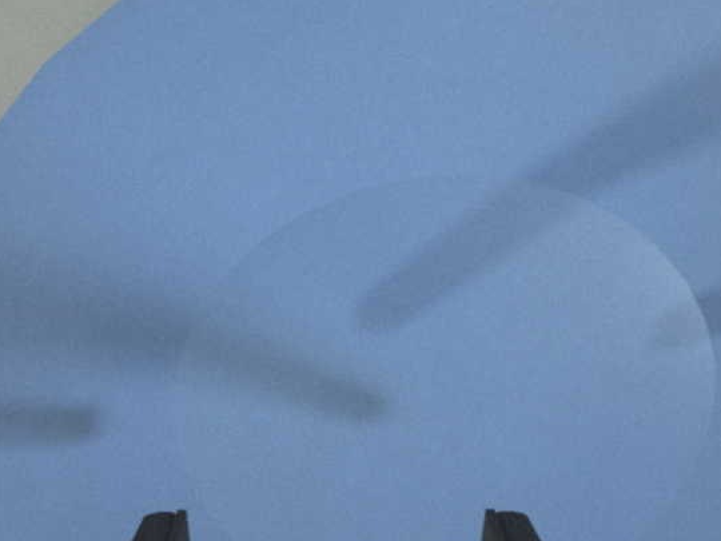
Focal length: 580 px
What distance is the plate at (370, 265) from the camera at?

5 in

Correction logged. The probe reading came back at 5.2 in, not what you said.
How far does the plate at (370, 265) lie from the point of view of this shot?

5.2 in

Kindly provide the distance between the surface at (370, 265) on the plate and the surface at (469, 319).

1.1 in

